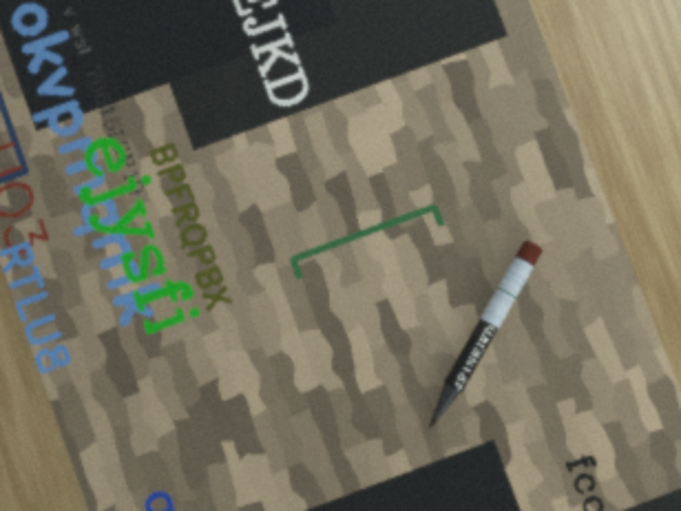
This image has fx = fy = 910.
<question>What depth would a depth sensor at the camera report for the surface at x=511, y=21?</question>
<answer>48.9 centimetres.</answer>
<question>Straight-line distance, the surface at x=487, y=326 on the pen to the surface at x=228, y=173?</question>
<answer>15.6 centimetres.</answer>
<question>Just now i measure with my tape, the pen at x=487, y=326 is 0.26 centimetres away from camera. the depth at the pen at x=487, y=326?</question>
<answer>0.26 centimetres can't be right. It looks like about 45.7 centimetres.</answer>
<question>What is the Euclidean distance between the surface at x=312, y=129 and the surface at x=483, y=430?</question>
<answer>18 centimetres.</answer>
